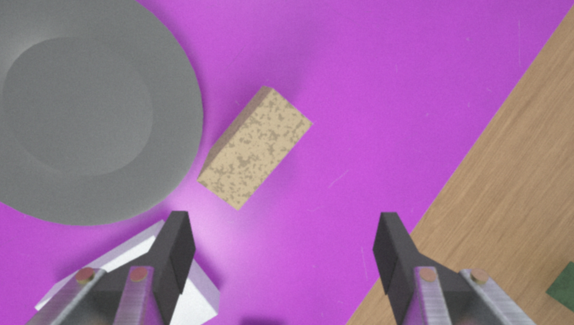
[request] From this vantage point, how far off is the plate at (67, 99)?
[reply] Looks like 275mm.
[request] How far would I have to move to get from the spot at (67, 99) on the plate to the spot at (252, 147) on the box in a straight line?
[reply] ~181mm
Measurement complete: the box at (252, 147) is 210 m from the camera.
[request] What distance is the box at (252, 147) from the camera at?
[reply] About 212mm, going by the photo. Is 210 m a typo?
